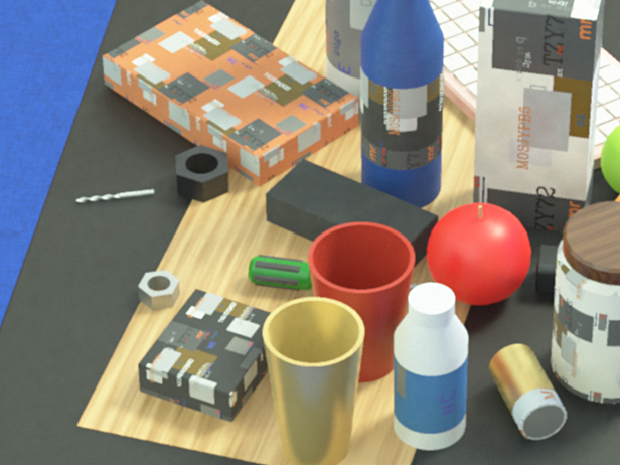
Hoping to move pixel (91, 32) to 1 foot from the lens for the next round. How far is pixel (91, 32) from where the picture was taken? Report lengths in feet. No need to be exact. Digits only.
12

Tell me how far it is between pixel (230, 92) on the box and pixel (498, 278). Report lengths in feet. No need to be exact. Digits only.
1

